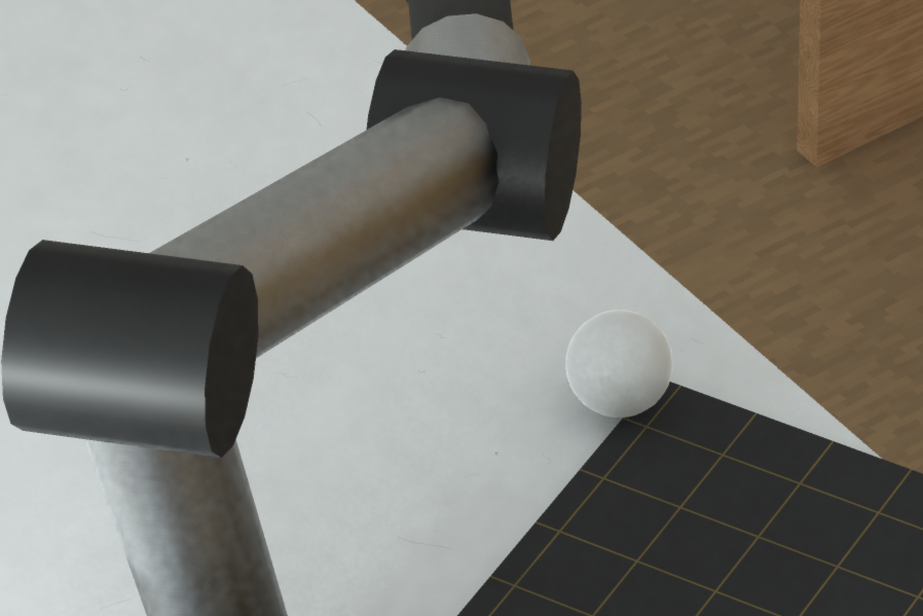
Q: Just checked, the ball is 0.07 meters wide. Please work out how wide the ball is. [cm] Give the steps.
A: True span = 7.0 cm (given)
There's nothing to calculate: the width is 7.0 cm.
